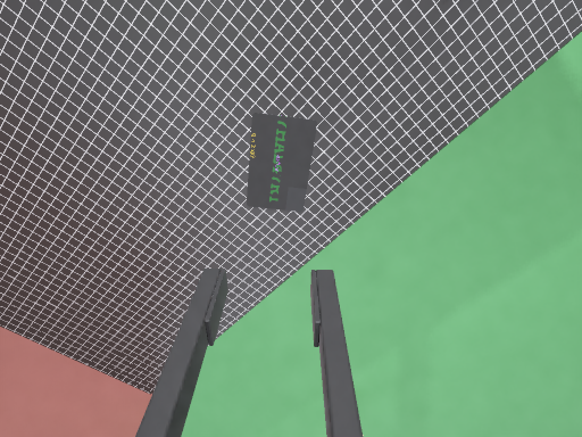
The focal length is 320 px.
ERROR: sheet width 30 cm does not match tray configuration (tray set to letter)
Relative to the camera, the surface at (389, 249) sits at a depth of 121.5 cm.
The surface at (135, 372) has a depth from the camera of 41.7 cm.
